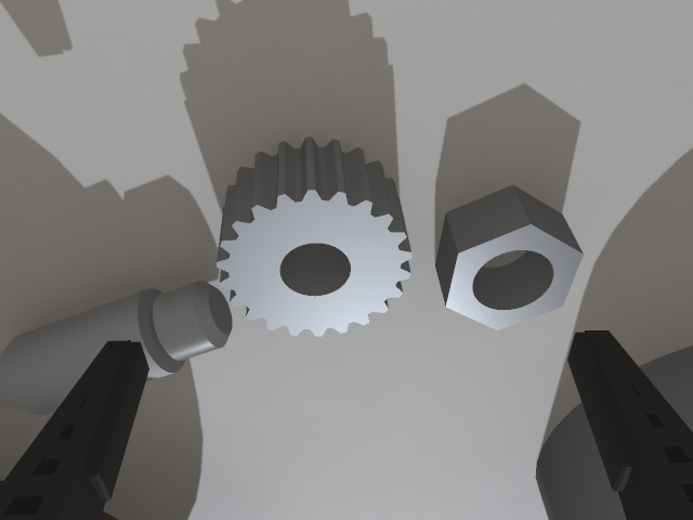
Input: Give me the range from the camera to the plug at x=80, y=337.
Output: 5.4 inches.
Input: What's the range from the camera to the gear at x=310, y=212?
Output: 4.5 inches.
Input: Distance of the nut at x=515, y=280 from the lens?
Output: 5.7 inches.
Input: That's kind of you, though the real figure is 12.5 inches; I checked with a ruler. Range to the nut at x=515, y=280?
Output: 12.5 inches.
